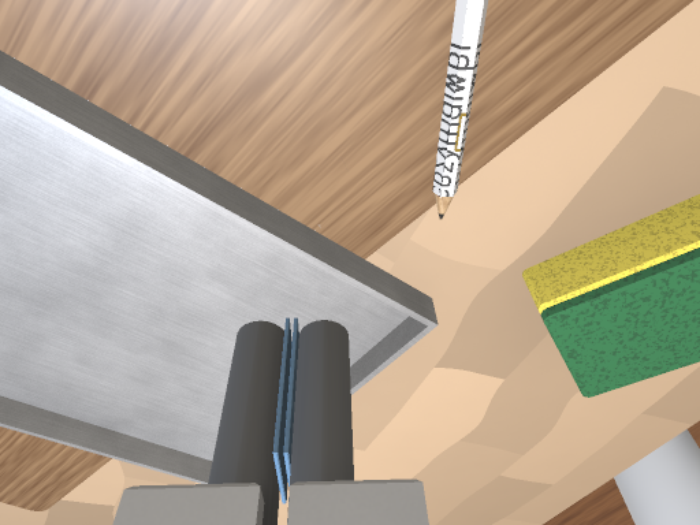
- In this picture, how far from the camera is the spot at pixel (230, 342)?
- 0.235m
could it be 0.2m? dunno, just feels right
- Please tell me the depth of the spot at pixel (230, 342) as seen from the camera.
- 0.235m
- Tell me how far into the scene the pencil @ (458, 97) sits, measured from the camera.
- 0.153m
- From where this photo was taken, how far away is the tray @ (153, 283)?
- 0.209m
